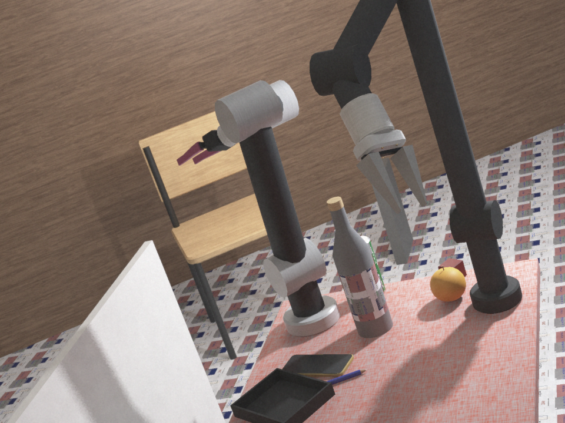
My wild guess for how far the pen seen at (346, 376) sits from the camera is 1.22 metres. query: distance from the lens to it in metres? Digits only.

1.96

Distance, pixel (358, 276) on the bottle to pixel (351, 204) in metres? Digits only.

2.91

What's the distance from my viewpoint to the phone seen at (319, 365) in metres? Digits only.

2.04

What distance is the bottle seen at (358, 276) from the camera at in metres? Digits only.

2.03

